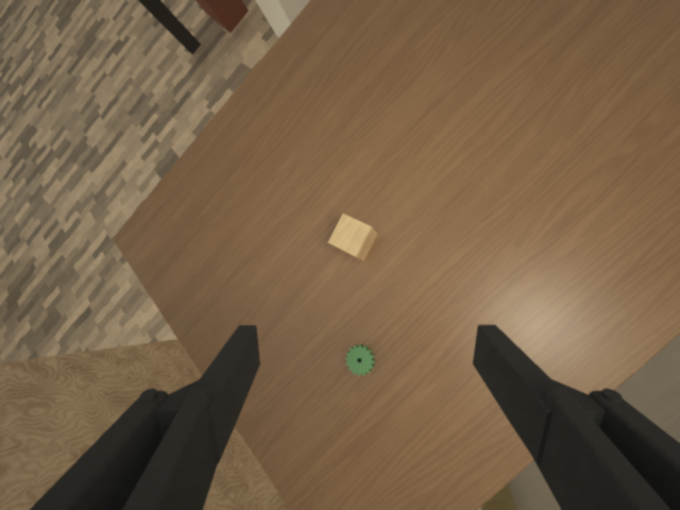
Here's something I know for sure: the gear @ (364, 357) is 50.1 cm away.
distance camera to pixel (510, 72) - 51.2 cm
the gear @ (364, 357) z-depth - 50.1 cm
